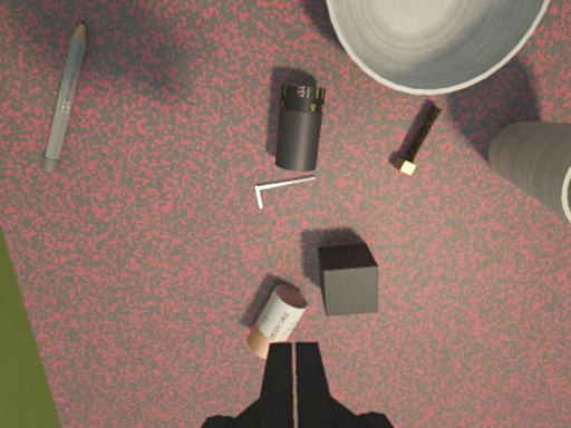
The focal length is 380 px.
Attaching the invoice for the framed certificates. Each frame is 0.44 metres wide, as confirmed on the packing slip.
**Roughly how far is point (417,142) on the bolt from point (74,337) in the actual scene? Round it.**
A string stretched from point (417,142) on the bolt to point (74,337) would measure 0.37 metres.

